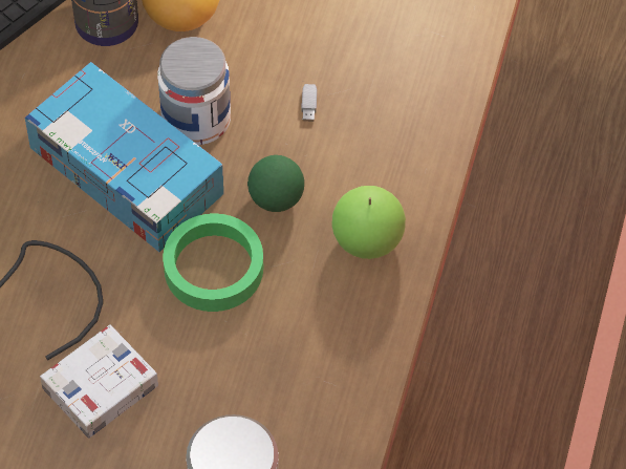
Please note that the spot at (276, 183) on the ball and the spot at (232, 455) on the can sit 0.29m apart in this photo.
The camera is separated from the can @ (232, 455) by 2.04m.
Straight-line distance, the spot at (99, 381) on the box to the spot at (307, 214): 0.28m.
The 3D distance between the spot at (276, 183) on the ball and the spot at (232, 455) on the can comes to 0.29m.
